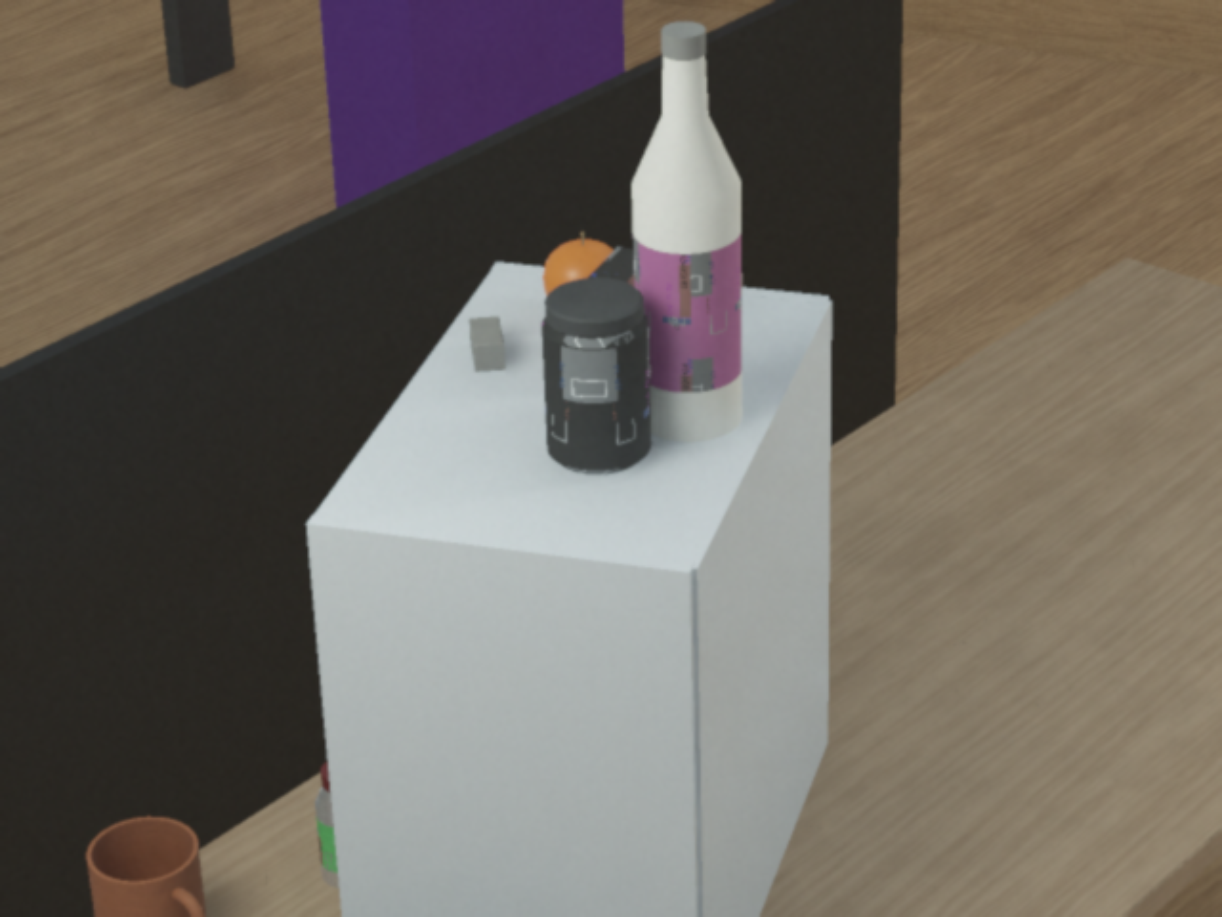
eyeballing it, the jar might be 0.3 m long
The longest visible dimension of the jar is 0.14 m.
